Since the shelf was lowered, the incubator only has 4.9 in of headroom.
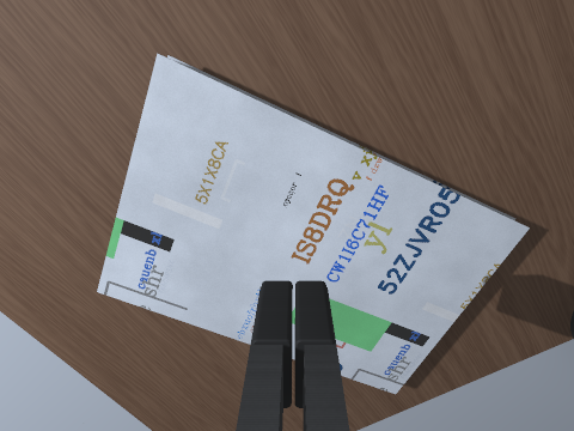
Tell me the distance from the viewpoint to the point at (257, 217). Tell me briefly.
Looks like 7.8 in.

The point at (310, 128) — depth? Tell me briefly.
Roughly 7 in from the viewpoint.

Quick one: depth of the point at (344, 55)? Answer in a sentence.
It's roughly 6.9 in from the lens.

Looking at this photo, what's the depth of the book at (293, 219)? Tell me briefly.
Maybe 7.8 in.

